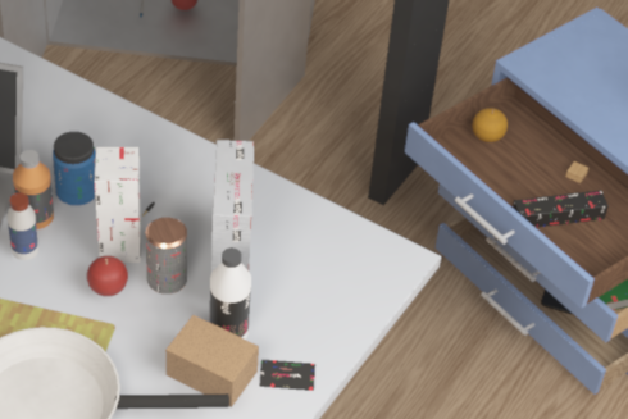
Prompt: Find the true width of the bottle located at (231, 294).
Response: 0.06 meters

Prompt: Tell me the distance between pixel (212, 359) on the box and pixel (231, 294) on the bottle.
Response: 0.1 meters

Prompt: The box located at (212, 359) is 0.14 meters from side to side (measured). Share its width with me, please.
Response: 0.14 meters

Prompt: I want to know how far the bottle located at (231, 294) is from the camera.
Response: 2.42 meters

